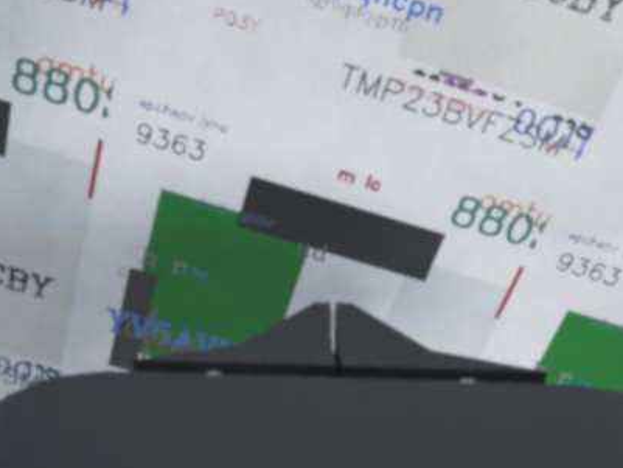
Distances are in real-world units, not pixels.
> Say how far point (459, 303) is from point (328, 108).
Measured in 3D, the distance from point (459, 303) to point (328, 108) is 6.2 cm.
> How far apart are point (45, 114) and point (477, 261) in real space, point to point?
Measured point to point, point (45, 114) and point (477, 261) are 11.1 cm apart.
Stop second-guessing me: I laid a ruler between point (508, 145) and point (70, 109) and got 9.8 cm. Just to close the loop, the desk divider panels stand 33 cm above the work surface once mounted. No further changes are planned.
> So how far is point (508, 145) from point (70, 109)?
A straight line from point (508, 145) to point (70, 109) would be 9.8 cm long.
